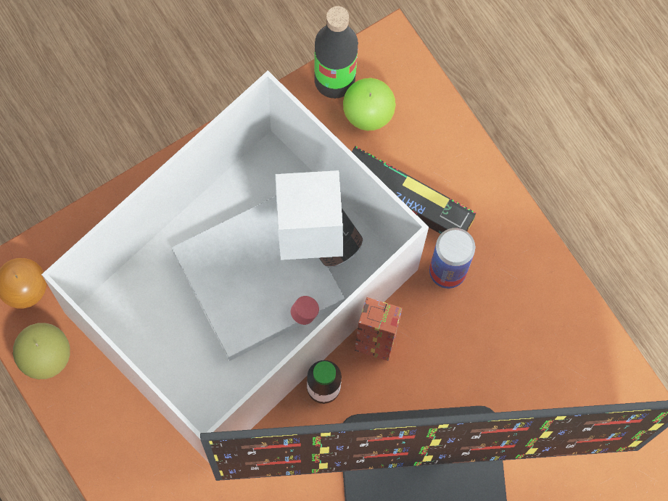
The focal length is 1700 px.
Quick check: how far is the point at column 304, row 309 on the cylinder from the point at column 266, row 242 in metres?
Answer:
0.12
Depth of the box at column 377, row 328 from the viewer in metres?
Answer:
2.21
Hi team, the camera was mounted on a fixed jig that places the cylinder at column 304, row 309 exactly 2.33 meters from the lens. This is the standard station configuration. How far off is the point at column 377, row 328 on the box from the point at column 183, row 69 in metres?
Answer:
1.1
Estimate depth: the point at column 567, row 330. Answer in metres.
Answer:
2.39
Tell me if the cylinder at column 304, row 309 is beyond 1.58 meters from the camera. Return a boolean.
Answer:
True
